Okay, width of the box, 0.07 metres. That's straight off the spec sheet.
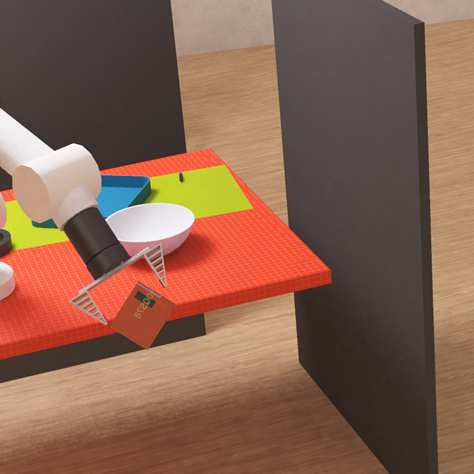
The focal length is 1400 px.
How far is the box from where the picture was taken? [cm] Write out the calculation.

Real size = 7.0 cm (given)
Edges: (124, 303), (161, 327)
Size in the image = √((161 - 124)² + (327 - 303)²) = 44 px
Depth = focal length × real size / size in the image = 1400 × 7.0 / 44 = 222.7 cm
